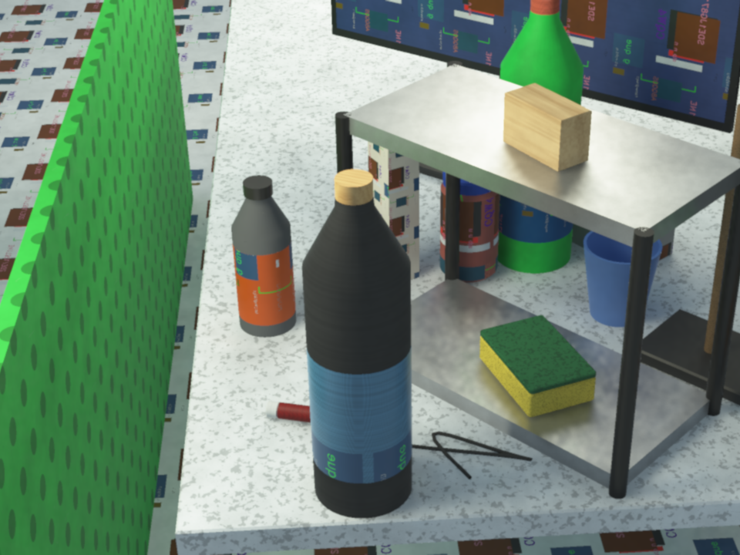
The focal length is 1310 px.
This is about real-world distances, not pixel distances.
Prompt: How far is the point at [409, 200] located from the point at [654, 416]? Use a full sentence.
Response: The direct distance between the point at [409, 200] and the point at [654, 416] works out to 364 millimetres.

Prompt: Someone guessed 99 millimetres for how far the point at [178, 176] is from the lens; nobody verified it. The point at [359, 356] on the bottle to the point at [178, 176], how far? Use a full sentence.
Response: The Euclidean distance from the point at [359, 356] on the bottle to the point at [178, 176] measures 1663 millimetres.

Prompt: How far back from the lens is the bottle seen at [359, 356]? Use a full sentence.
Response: The range from the camera to the bottle seen at [359, 356] is 1054 millimetres.

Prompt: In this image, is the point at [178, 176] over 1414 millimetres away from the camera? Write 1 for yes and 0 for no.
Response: 1

